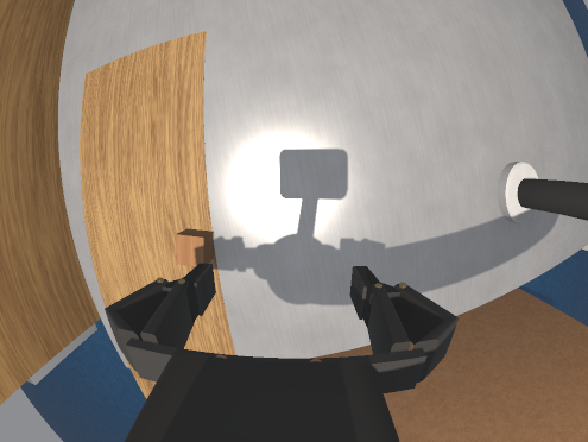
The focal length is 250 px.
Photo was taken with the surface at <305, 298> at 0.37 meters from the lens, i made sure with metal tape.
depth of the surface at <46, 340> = 0.431 meters
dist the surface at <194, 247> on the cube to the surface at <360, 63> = 0.355 meters
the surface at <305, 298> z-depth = 0.37 meters
